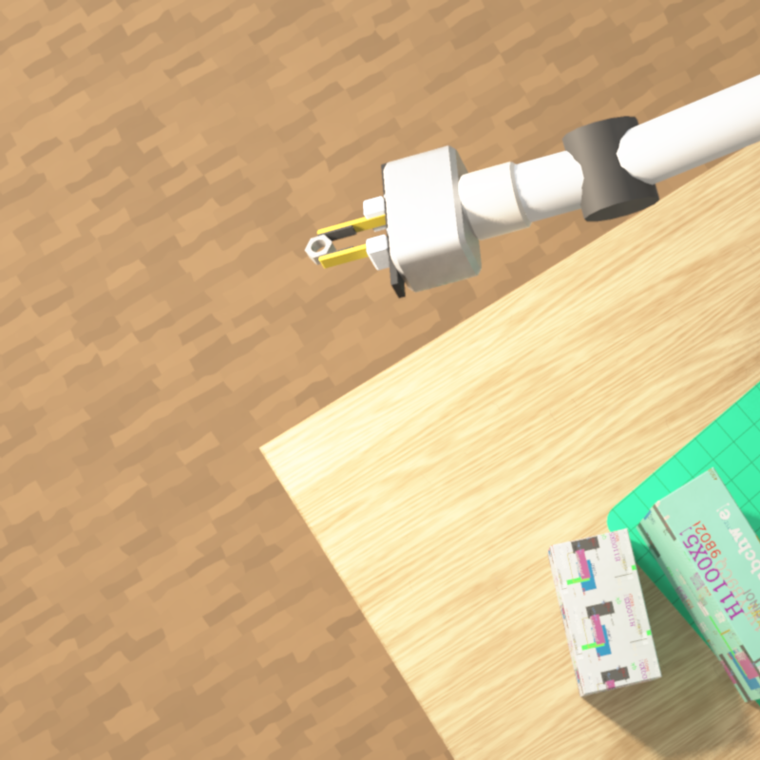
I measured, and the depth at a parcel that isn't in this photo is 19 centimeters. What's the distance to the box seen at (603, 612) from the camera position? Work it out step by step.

Actual size ≈ 7.1 cm
Edges: (563, 621), (644, 603)
Size in pixels = √((644 - 563)² + (621 - 603)²) = 83 px
Focal length ≈ 2730 px
Depth = focal length × actual size / size in pixels = 2730 × 7.1 / 83 = 233.5 cm
